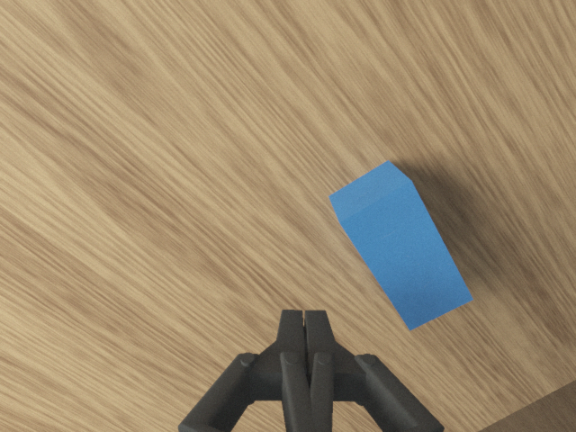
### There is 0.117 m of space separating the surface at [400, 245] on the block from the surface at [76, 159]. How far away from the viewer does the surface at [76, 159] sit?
0.124 m.

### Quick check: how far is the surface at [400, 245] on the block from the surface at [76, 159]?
0.117 m.

